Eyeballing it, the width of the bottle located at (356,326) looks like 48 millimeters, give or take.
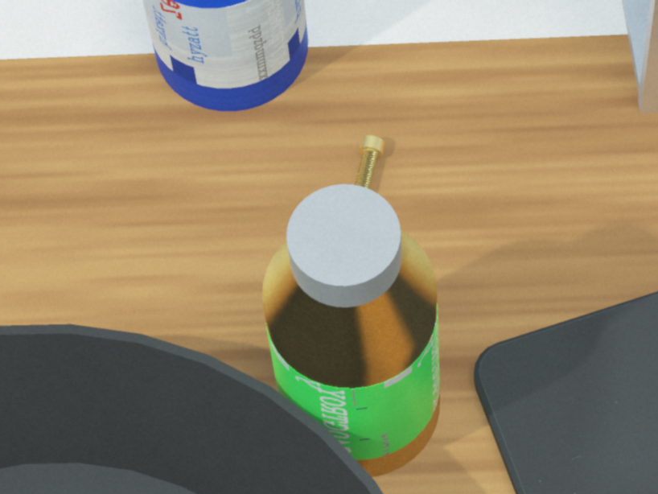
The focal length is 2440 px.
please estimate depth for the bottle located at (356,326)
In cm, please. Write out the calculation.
Actual span ≈ 4.7 cm
Edge pixels: (268, 335), (437, 326)
Span in the image = √((437 − 268)² + (335 − 326)²) = 169 px
Depth = focal length × actual span / span in the image = 2440 × 4.7 / 169 = 67.9 cm
